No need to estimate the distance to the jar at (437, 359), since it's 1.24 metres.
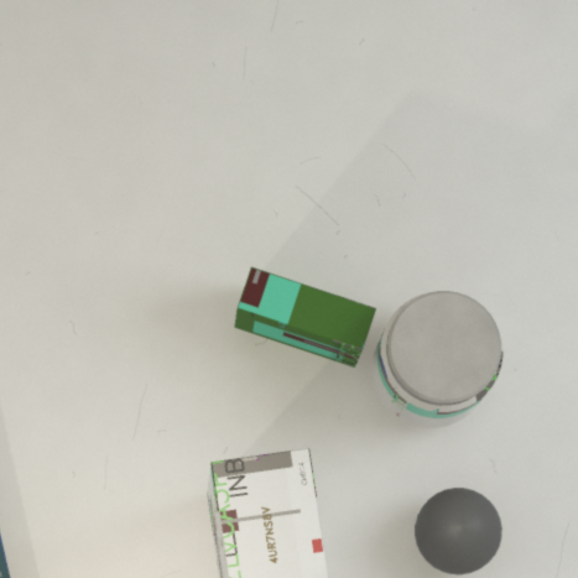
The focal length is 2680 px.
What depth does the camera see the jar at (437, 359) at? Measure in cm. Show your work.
Depth ≈ 124.0 cm (given)
There's nothing to calculate: the depth is 124.0 cm.
